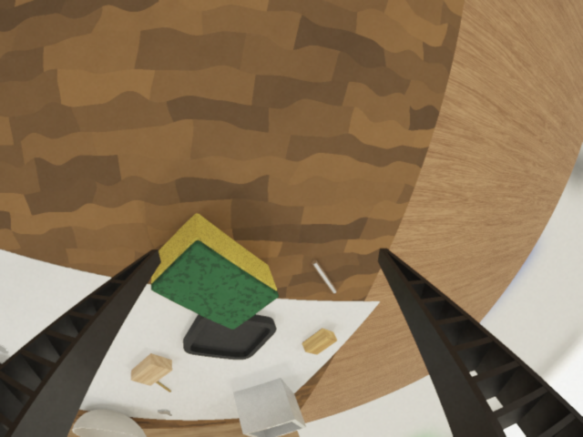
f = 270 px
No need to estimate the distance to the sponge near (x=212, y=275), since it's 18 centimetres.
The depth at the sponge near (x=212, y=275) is 18 centimetres.
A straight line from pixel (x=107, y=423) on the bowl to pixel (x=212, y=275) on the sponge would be 43.5 centimetres long.
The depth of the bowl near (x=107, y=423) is 29.7 centimetres.
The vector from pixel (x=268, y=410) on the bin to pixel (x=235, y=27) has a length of 48 centimetres.
